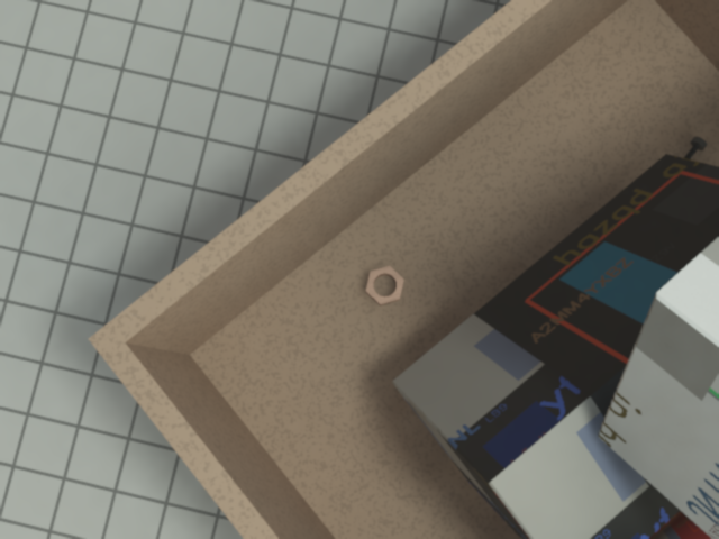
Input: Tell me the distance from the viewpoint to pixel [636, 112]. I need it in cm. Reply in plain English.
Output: I'd say 45.1 cm.
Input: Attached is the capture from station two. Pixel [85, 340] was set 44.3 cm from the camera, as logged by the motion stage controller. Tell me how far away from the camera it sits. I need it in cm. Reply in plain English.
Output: It's 44.3 cm.
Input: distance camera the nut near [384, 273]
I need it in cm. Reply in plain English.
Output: 43.4 cm.
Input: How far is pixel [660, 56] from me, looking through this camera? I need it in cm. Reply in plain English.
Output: 45.4 cm from the camera.
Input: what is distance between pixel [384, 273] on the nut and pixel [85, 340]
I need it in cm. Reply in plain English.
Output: I get 14.5 cm.
